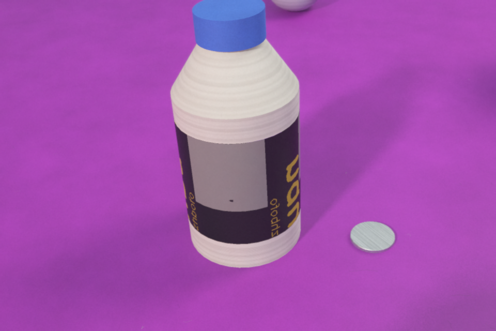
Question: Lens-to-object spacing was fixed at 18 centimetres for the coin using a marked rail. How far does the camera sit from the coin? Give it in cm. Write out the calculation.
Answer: Depth ≈ 18.0 cm (from the question)
So the depth is 18.0 cm.
